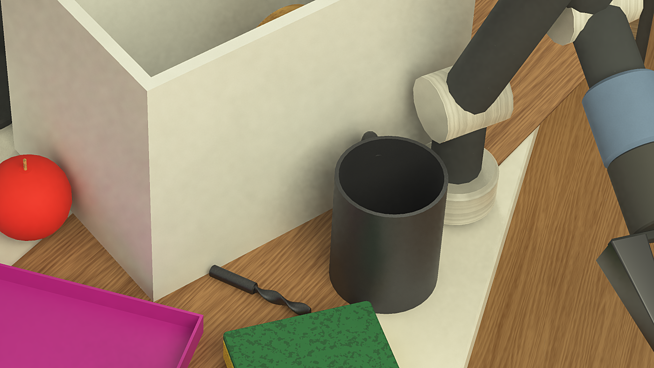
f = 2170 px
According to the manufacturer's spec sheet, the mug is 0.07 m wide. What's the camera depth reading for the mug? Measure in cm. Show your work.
True size ≈ 7.0 cm (as stated)
Endpoints: (332, 217), (442, 229)
Size in the image = √((442 - 332)² + (229 - 217)²) = 111 px
Distance from the camera = focal length · true size / size in the image = 2170 · 7.0 / 111 = 136.8 cm
